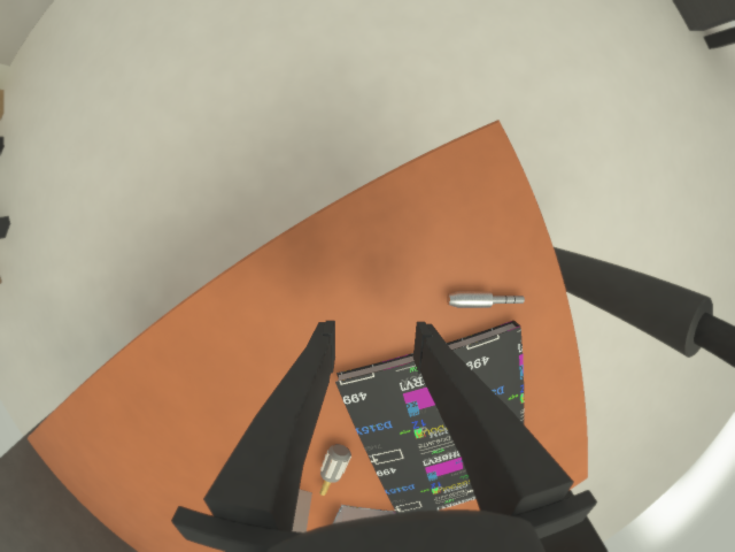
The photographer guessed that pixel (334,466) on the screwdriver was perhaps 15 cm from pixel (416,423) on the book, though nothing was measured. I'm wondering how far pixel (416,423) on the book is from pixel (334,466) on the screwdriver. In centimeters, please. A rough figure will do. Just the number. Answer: 8
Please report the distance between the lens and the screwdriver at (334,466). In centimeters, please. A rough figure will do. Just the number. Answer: 22
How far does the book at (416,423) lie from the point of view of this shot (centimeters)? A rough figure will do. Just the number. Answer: 22
